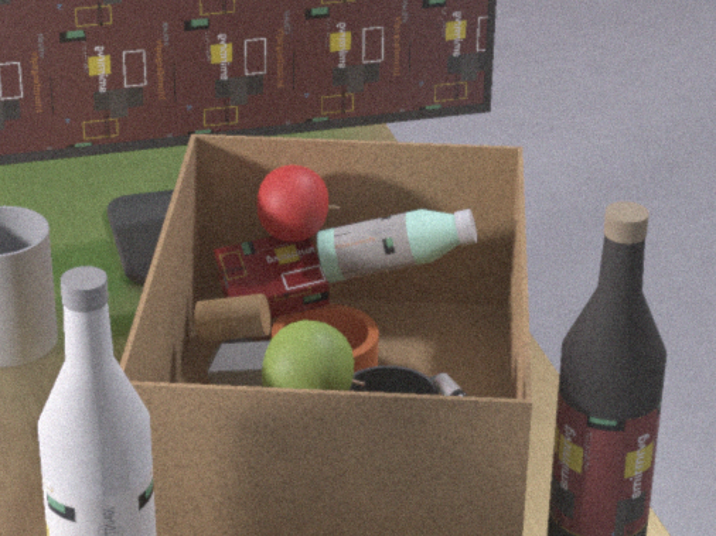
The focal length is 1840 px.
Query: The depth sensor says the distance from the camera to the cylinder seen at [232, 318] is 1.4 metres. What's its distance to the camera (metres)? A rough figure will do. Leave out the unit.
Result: 1.4
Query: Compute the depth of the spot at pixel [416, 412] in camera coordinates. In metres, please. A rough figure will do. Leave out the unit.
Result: 1.2
